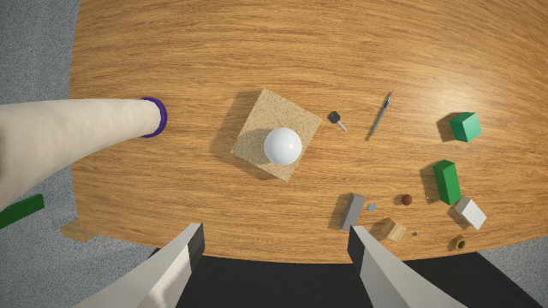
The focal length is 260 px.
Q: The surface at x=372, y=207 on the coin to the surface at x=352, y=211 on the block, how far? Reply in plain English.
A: The straight-line distance between the surface at x=372, y=207 on the coin and the surface at x=352, y=211 on the block is 6 centimeters.
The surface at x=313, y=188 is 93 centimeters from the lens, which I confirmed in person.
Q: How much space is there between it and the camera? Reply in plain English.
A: Along the camera's viewing axis, the surface at x=313, y=188 is 93 centimeters out.
